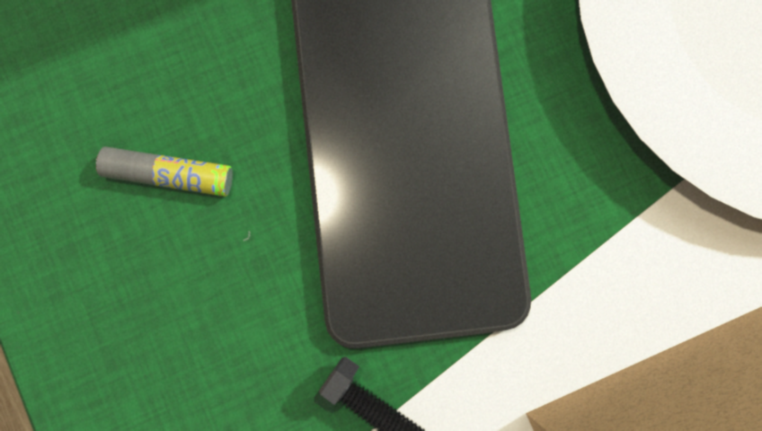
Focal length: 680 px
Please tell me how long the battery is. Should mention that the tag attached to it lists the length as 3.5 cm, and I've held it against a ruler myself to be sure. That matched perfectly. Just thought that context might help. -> 3.5 cm.
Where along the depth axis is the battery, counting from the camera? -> 17.5 cm.
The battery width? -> 0.8 cm.
